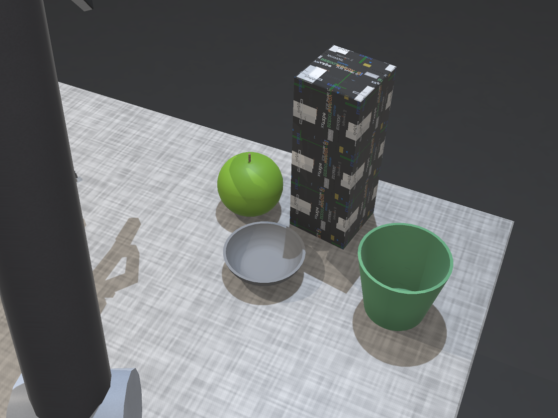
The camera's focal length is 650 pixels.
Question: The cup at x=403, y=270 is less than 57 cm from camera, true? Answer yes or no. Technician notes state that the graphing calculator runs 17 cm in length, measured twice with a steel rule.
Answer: no

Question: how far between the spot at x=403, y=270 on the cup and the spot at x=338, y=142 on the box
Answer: 15 cm

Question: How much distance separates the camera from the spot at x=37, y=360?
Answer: 40 cm

